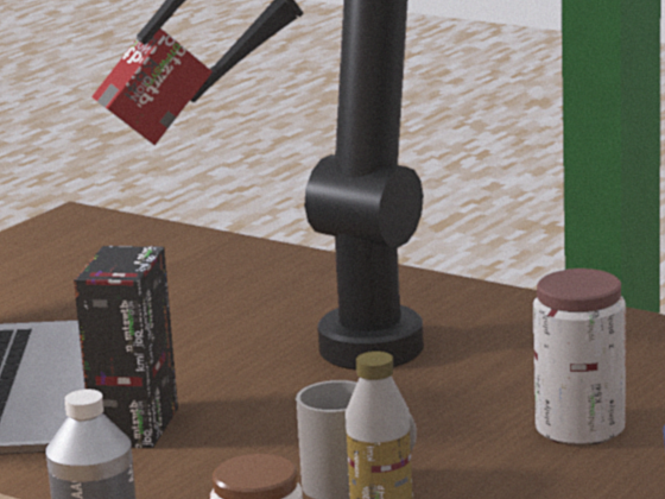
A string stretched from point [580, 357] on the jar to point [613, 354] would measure 3 cm.
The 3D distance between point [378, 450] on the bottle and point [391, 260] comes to 41 cm.
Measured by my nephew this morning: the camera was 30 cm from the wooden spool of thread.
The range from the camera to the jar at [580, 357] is 197 cm.
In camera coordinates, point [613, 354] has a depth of 198 cm.
